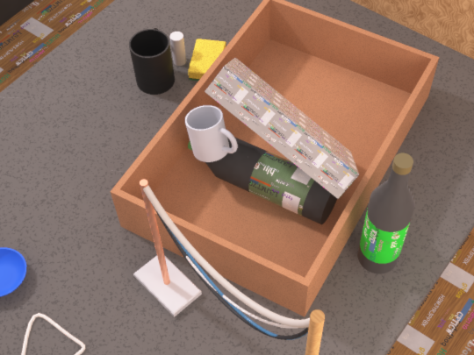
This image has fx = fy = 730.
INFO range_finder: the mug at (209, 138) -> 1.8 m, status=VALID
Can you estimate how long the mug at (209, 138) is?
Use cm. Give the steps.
Distance ≈ 180.0 cm (as stated)
Edge pixels: (195, 108), (220, 158)
Apparent size = sqrt((220 - 195)^2 + (158 - 108)^2) = 56 px
Real size = distance * apparent size / focal length = 180.0 * 56 / 730 = 13.8 cm
